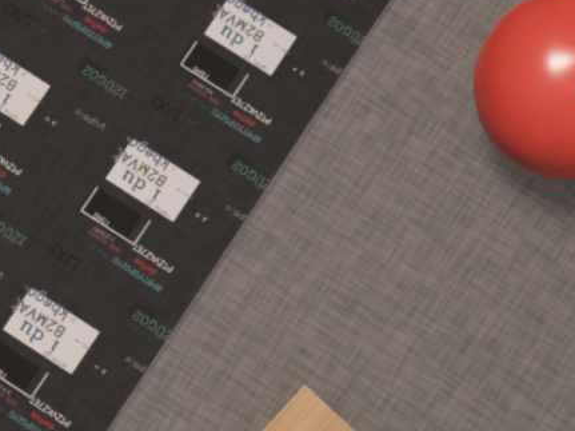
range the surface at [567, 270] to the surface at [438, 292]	1.8 inches
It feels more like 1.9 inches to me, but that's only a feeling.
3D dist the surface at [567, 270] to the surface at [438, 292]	1.8 inches
